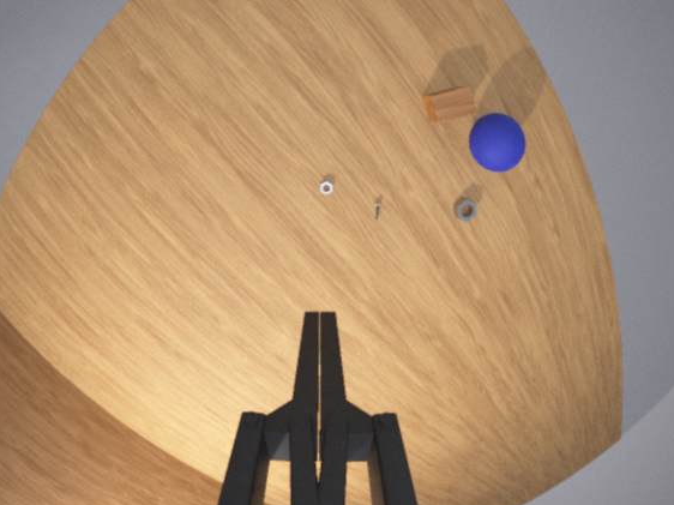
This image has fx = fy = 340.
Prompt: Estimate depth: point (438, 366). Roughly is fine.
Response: 51 centimeters

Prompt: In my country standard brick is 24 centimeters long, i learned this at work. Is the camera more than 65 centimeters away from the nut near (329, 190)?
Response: no

